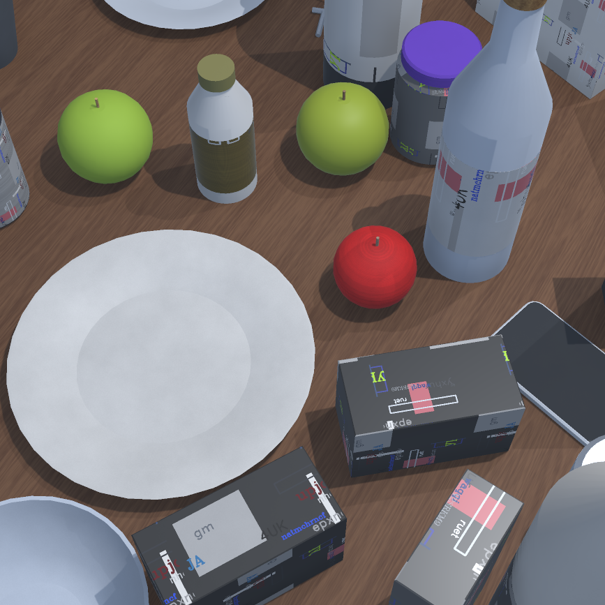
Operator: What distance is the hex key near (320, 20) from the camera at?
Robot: 41.5 inches
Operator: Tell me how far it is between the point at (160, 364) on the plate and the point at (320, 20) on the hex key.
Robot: 16.5 inches
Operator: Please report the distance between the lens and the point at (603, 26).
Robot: 36.8 inches
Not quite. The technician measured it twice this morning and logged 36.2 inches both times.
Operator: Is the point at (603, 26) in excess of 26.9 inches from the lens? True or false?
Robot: True
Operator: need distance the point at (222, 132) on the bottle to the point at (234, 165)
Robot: 1.7 inches
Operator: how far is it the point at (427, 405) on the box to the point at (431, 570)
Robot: 6.9 inches
